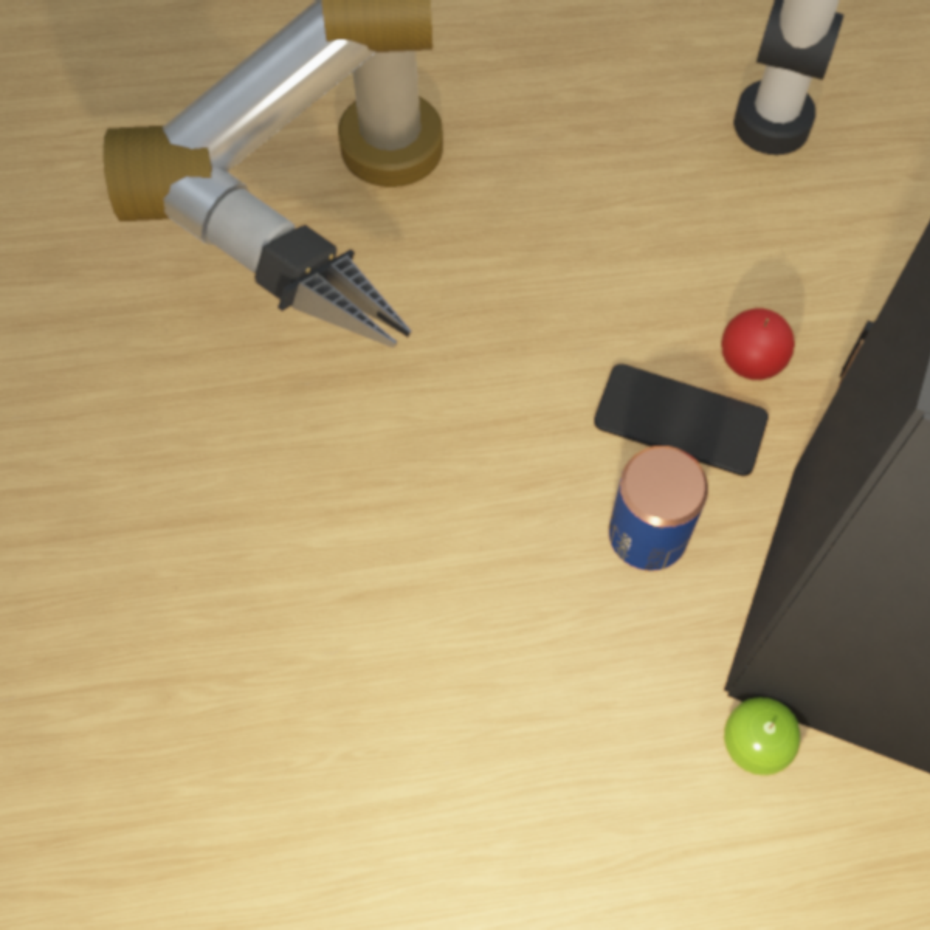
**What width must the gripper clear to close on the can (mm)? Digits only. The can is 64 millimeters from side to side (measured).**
64

